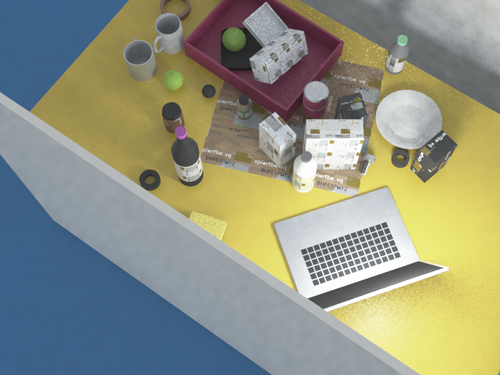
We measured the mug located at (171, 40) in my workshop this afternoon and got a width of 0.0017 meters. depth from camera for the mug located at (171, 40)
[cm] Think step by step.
0.0017 meters can't be right, so I'll go by the picture.
Actual span ~ 8.1 cm
Edge pixels: (156, 32), (182, 34)
Span in pixels = sqrt((182 - 156)**2 + (34 - 32)**2) = 26 px
Focal length ~ 750 px
Depth = focal length * actual span / span in pixels = 750 * 8.1 / 26 = 233.7 cm
